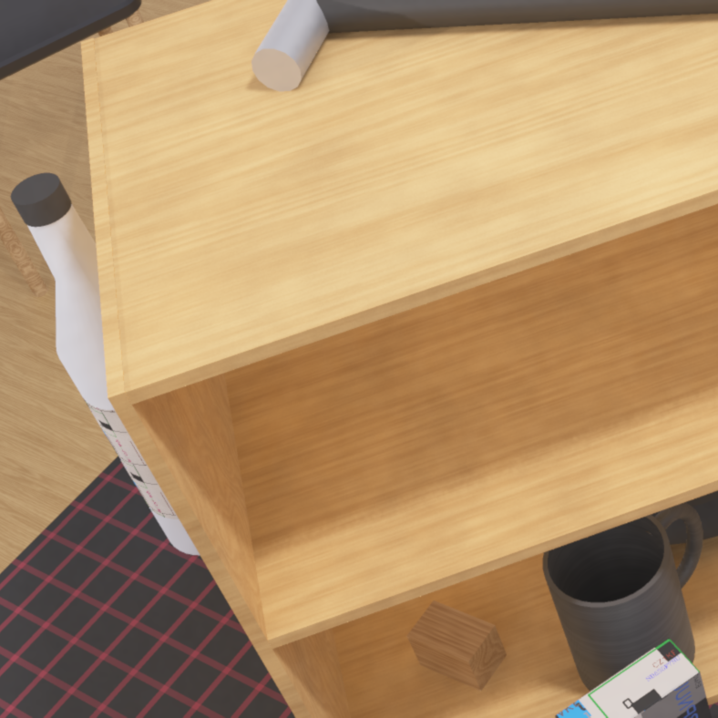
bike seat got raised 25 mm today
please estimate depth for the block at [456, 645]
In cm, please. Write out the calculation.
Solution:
Actual span ~ 5.7 cm
Edge pixels: (414, 626), (499, 663)
Apparent span = sqrt((499 - 414)**2 + (663 - 626)**2) = 93 px
Focal length ~ 1560 px
Distance = focal length * actual span / apparent span = 1560 * 5.7 / 93 = 95.6 cm
